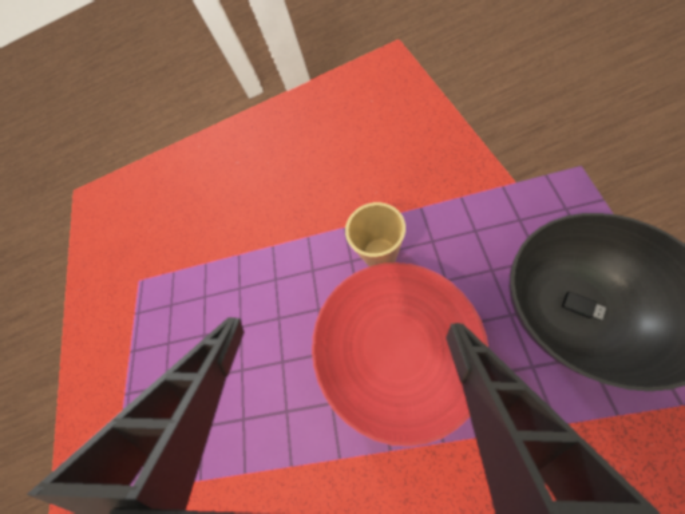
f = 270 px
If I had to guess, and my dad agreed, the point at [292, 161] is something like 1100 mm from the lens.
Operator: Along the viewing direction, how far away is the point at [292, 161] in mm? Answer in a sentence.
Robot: The range from the camera to the point at [292, 161] is 472 mm.
